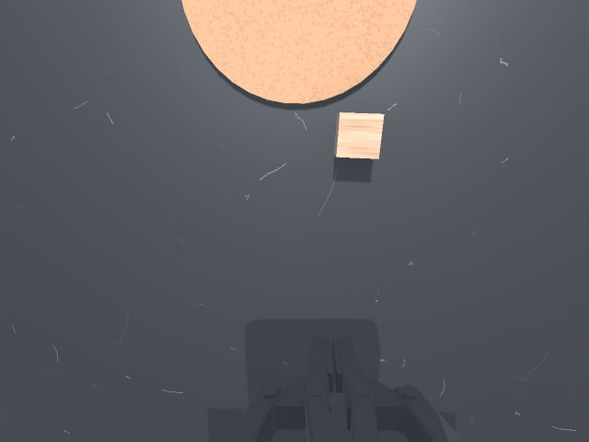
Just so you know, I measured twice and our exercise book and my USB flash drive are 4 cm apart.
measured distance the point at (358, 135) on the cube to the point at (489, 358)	15.4 cm
